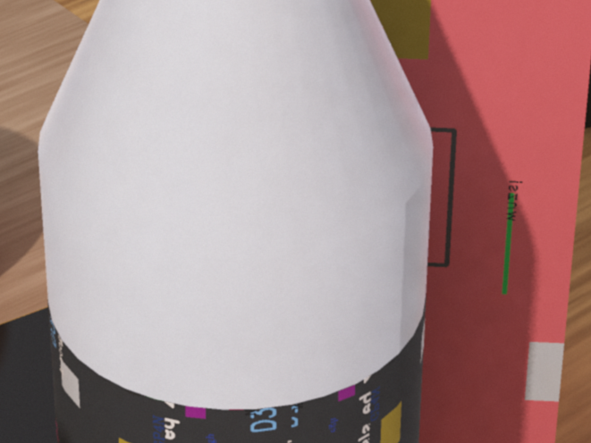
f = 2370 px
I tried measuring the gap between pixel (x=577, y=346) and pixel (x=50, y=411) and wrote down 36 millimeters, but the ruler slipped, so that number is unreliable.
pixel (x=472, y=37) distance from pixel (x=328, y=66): 69 millimeters
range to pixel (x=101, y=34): 435 millimeters
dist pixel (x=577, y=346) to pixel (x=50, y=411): 159 millimeters
